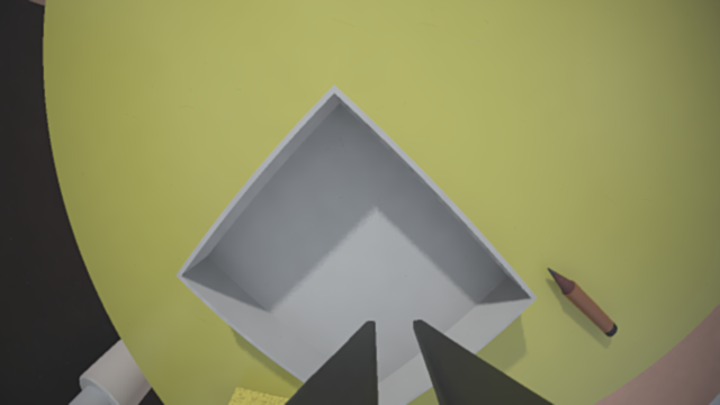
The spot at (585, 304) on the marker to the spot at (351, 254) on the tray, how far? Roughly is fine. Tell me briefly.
That's roughly 22 cm.

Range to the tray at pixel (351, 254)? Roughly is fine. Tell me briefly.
23 cm from the camera.

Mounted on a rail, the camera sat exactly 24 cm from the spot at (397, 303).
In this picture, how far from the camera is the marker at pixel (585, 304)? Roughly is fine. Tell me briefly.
That's 23 cm.

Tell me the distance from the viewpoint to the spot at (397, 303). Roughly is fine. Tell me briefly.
The depth is 24 cm.

